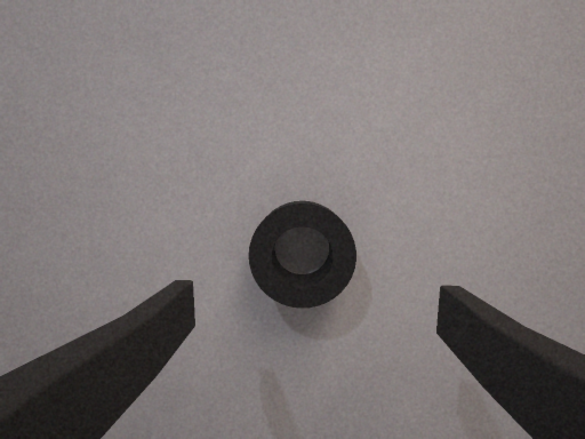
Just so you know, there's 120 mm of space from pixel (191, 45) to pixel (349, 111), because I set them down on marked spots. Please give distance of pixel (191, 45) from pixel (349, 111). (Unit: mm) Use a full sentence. Measured in 3D, the distance from pixel (191, 45) to pixel (349, 111) is 120 mm.
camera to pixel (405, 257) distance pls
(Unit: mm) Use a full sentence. Seen from the camera, pixel (405, 257) lies at a depth of 206 mm.
